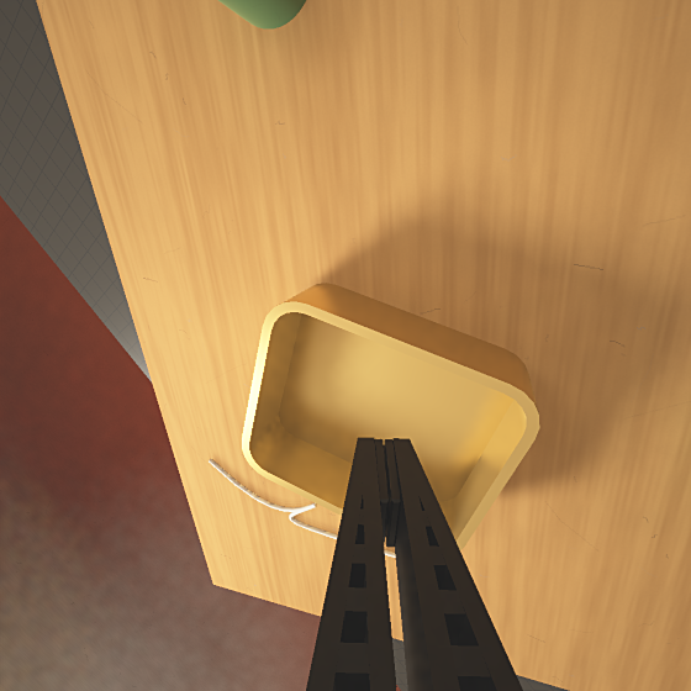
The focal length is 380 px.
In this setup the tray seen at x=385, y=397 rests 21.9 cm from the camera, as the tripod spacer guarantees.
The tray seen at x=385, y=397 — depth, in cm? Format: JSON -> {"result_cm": 21.9}
